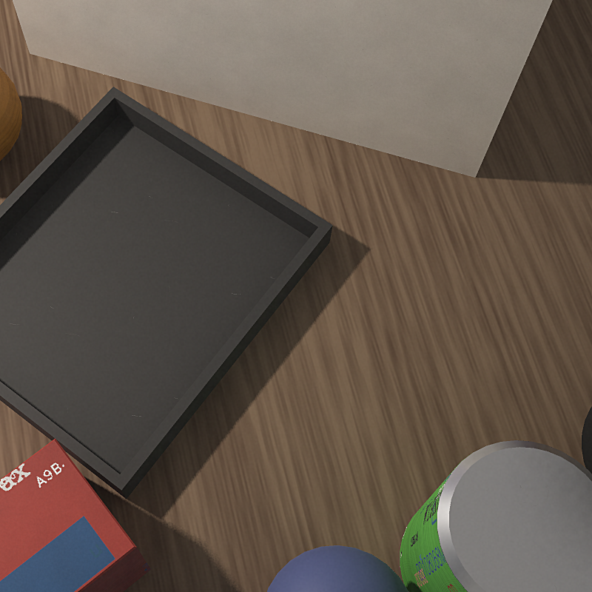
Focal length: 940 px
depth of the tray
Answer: The depth is 55 cm.
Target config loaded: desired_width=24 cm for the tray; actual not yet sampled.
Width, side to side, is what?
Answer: It's about 16.7 cm across.
